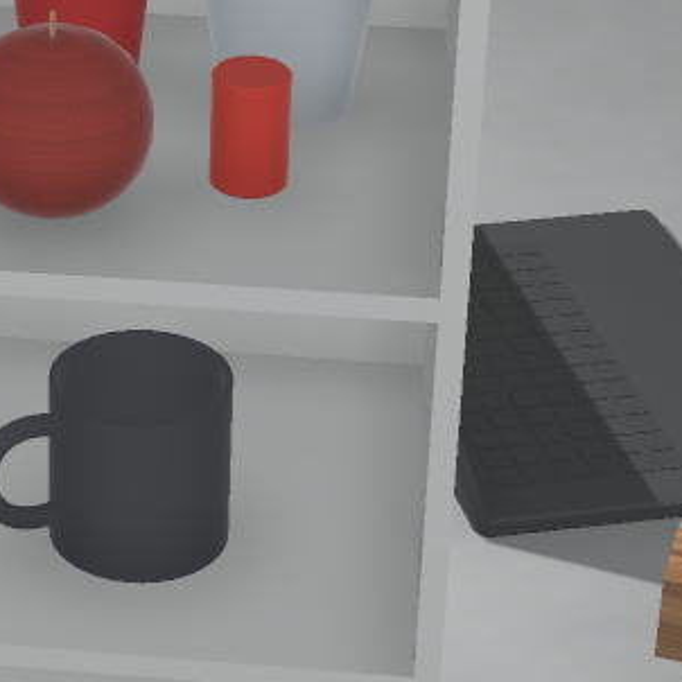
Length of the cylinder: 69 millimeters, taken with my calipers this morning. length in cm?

6.9

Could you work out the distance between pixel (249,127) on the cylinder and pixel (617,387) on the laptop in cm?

76.8

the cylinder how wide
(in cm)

3.9

